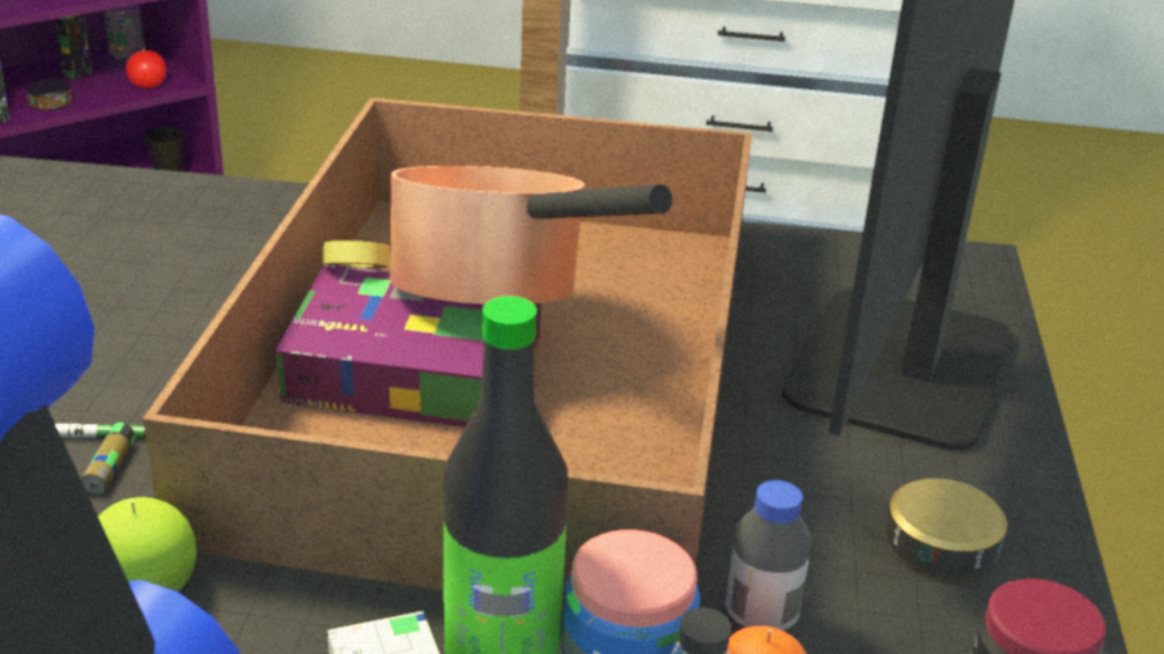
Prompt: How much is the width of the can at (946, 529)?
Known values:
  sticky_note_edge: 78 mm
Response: 82 mm

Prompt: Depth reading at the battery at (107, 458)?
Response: 1163 mm

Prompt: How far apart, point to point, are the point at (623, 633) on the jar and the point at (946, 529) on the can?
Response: 323 mm

